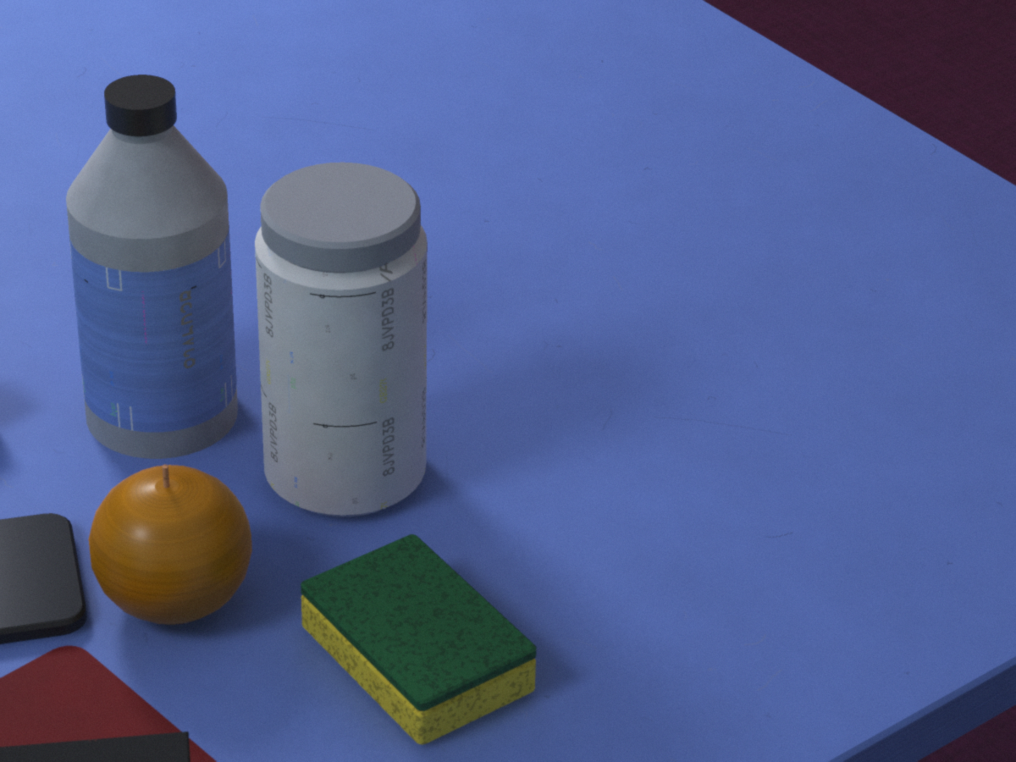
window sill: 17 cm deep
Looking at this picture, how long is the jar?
Roughly 15.4 cm.
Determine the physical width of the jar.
Roughly 7.1 cm.
